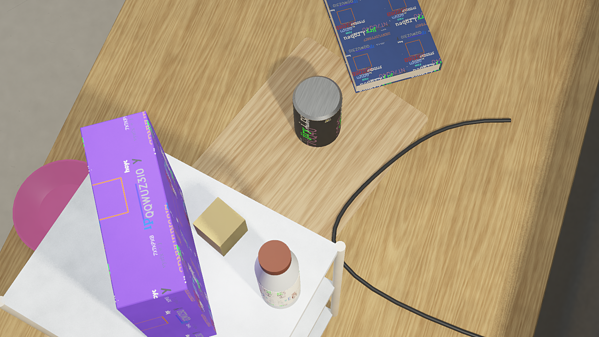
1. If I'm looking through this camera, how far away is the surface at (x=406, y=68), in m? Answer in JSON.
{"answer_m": 1.339}
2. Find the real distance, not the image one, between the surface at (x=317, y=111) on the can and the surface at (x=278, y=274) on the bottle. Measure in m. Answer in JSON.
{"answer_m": 0.5}
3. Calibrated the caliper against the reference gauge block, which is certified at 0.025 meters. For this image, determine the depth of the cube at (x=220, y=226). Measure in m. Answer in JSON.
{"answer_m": 0.862}
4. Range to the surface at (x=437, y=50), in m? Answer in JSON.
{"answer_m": 1.351}
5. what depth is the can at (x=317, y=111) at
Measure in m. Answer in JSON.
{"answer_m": 1.222}
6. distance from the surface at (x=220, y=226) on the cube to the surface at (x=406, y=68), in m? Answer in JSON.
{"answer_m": 0.584}
